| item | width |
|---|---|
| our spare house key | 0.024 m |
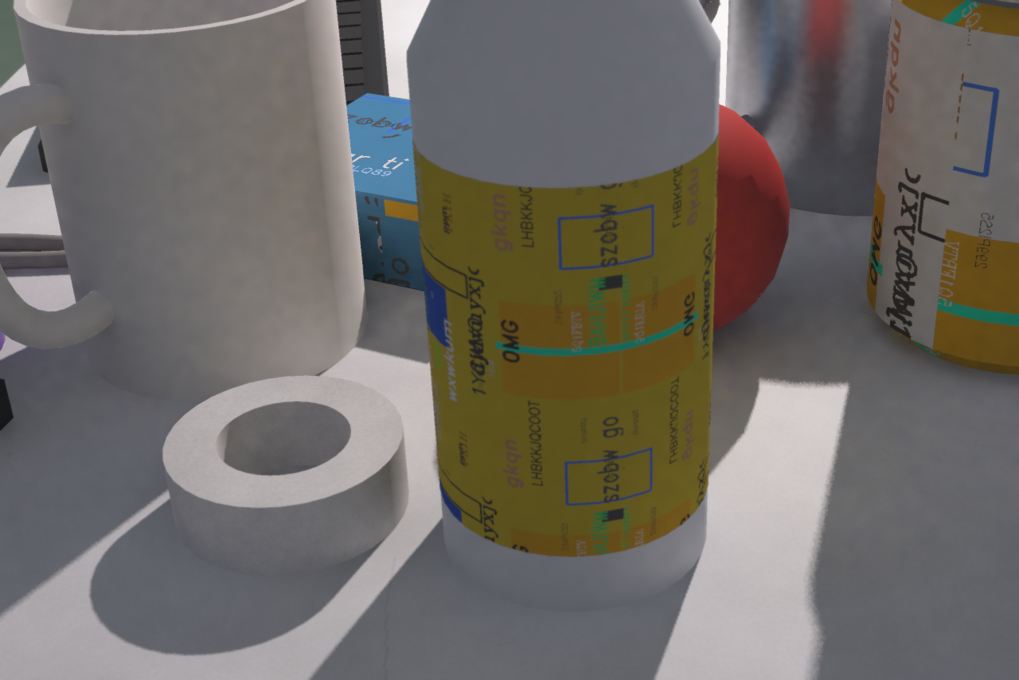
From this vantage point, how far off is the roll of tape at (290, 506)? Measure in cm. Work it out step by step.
Real size: about 5.5 cm
Opposite edges: (169, 493), (405, 457)
Apparent size = sqrt((405 - 169)^2 + (493 - 457)^2) = 239 px
Focal length: about 1470 px
Distance from the camera = focal length * real size / apparent size = 1470 * 5.5 / 239 = 33.8 cm
